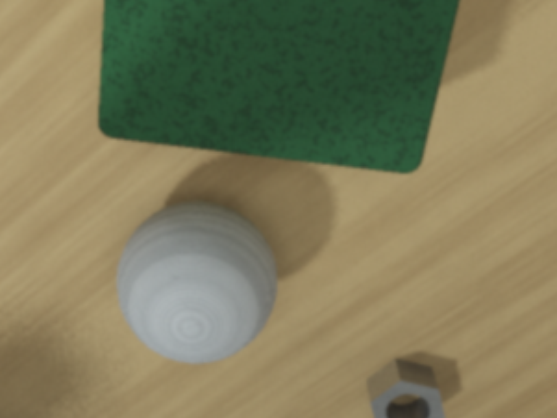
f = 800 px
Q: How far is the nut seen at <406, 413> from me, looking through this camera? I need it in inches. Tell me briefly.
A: Approximately 9.5 in.
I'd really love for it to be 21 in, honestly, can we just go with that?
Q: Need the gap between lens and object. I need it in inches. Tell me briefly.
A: About 9.5 in from the camera.
